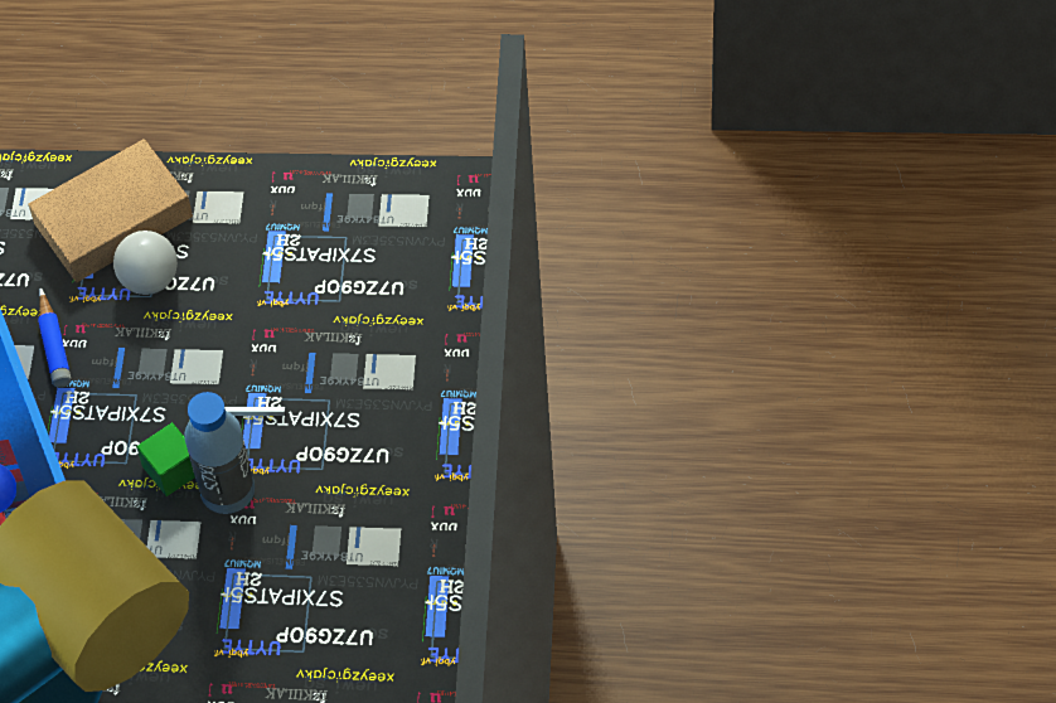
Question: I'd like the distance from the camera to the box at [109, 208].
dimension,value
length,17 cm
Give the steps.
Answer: Real span = 17.0 cm, as given
Edge pixels: (49, 244), (171, 175)
Span in the image = sqrt((171 - 49)^2 + (244 - 175)^2) = 140 px
Focal length ≈ 2770 px
Depth = focal length * real span / span in the image = 2770 * 17.0 / 140 = 336.4 cm
